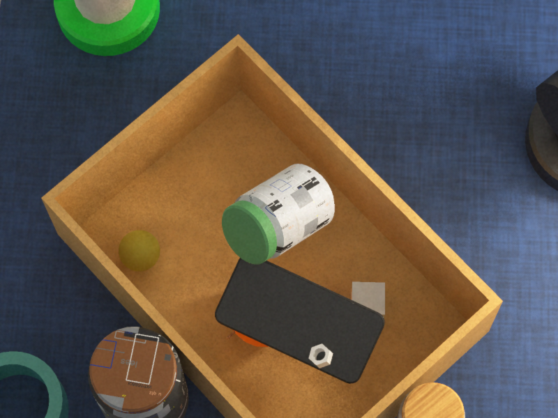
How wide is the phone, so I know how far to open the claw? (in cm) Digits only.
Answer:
7
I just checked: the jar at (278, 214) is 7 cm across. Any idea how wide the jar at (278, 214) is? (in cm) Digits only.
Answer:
7
